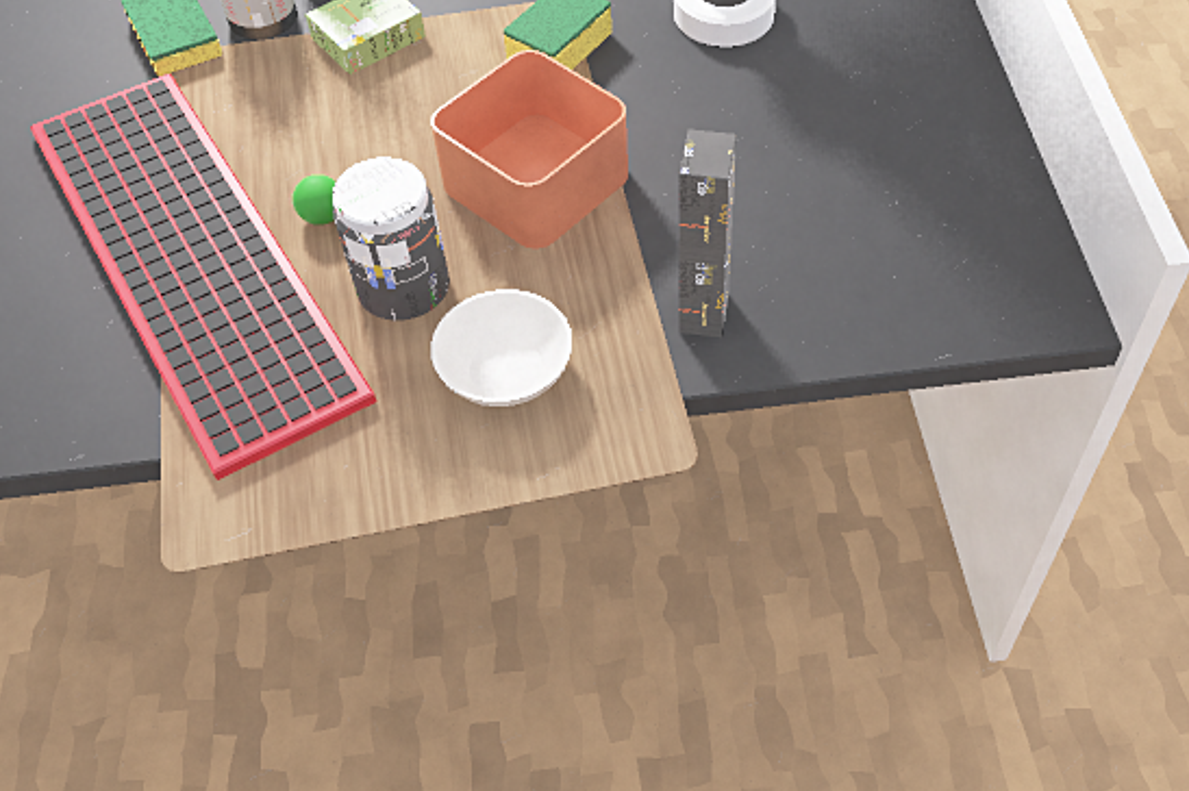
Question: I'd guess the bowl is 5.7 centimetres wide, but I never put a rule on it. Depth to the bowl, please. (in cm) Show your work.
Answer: Real size ≈ 10.8 cm
Opposite edges: (431, 347), (570, 347)
Size in pixels = 570 − 431 = 139 px
Focal length ≈ 1350 px
Distance = focal length × real size ÷ size in pixels = 1350 × 10.8 ÷ 139 = 104.9 cm
